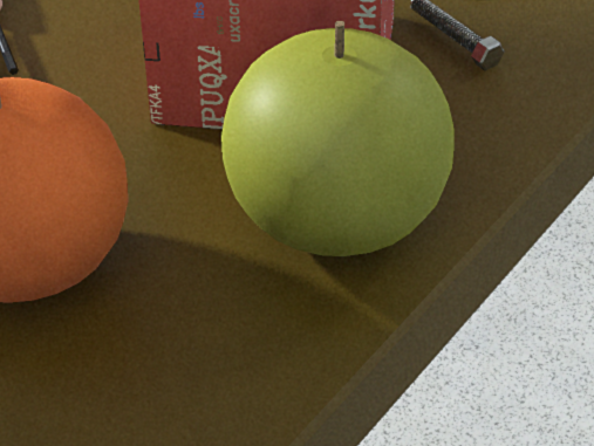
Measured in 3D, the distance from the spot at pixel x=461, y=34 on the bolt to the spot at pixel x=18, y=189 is 18.1 cm.
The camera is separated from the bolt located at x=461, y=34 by 47 cm.
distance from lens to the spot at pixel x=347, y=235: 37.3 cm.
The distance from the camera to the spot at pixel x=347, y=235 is 37.3 cm.
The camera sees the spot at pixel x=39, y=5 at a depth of 49.6 cm.
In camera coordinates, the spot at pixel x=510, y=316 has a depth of 147.7 cm.
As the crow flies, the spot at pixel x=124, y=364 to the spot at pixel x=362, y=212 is 7.4 cm.
